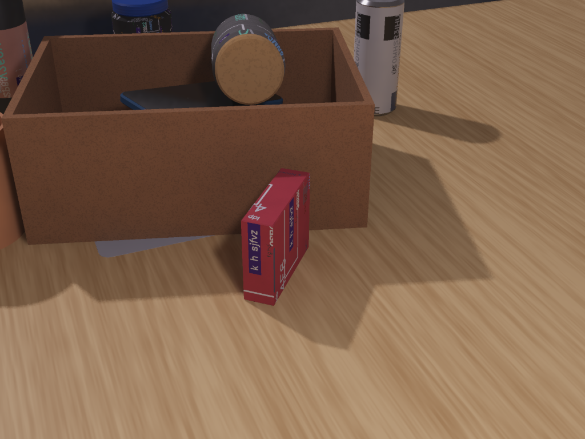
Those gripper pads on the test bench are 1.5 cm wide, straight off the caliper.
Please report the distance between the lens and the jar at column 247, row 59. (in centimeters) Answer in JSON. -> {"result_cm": 67.6}
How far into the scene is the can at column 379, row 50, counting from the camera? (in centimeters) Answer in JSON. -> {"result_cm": 86.7}
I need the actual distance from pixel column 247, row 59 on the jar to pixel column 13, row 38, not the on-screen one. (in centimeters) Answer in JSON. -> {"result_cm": 30.5}
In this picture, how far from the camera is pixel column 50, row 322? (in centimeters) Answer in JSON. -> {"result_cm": 59.3}
